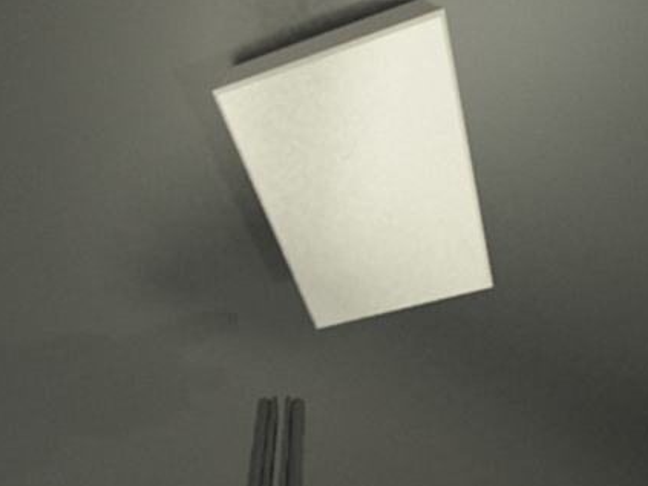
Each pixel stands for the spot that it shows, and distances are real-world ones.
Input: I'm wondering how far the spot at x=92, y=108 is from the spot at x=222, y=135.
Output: 1.6 inches.
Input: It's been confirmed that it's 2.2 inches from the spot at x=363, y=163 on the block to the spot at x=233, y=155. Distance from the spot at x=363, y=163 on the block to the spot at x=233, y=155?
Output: 2.2 inches.
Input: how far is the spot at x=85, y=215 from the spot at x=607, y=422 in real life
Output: 10.2 inches.
